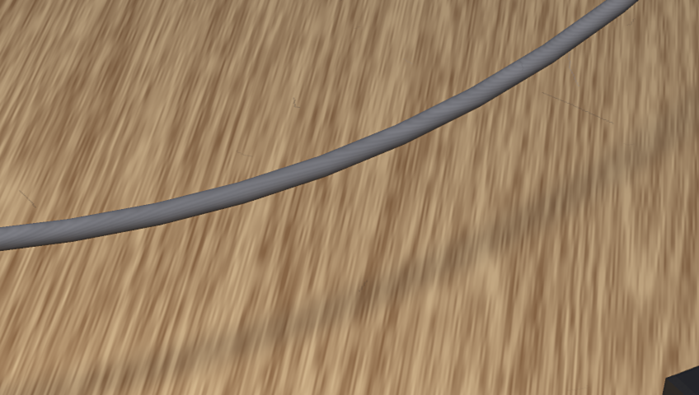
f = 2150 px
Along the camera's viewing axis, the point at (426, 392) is 76 cm out.
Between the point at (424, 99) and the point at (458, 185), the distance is 6.4 cm.
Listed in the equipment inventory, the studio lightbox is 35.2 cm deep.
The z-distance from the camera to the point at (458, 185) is 86.7 cm.
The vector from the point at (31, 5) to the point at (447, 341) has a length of 28.3 cm.
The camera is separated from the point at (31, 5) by 95.8 cm.
